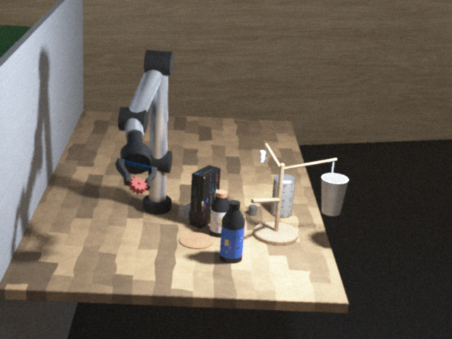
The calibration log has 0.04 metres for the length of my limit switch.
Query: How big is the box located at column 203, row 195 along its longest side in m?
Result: 0.18 metres.
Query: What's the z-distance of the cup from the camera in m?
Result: 2.17 metres.
